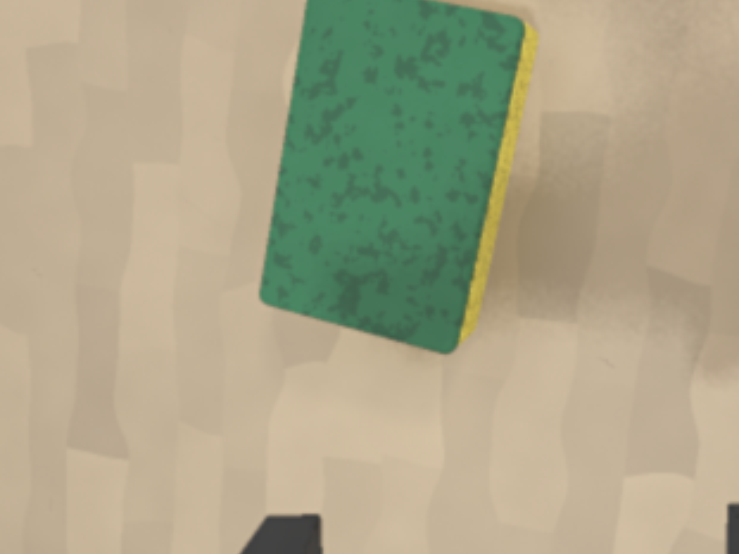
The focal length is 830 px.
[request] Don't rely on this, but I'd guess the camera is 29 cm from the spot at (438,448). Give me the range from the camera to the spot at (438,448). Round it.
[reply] roughly 25 cm
